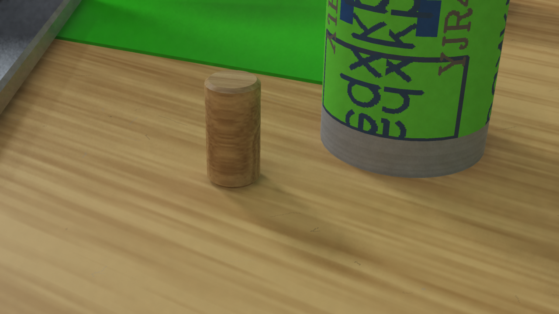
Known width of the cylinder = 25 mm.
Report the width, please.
25 mm
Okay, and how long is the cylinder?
55 mm
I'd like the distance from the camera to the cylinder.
336 mm
